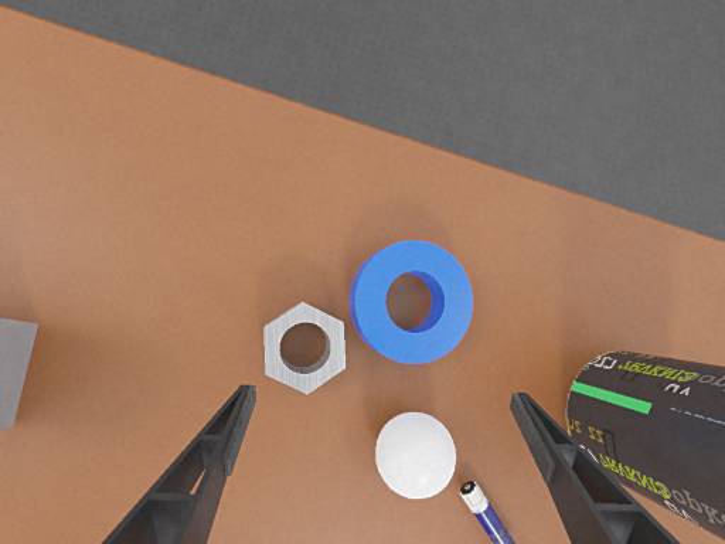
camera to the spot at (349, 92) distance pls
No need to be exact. approx. 122 centimetres
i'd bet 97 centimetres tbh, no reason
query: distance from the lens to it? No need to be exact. approx. 122 centimetres
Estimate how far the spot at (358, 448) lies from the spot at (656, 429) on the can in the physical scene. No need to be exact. approx. 14 centimetres
